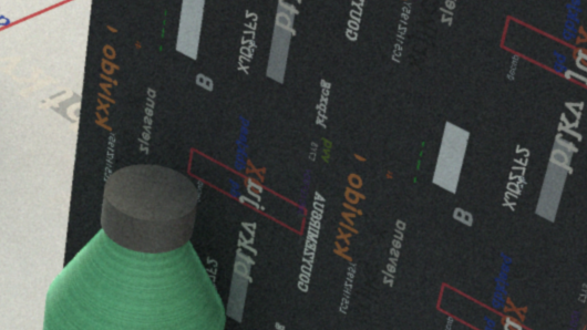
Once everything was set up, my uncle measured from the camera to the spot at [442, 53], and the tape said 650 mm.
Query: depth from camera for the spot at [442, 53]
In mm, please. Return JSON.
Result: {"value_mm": 650}
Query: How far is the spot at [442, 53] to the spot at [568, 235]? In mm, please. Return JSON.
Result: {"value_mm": 65}
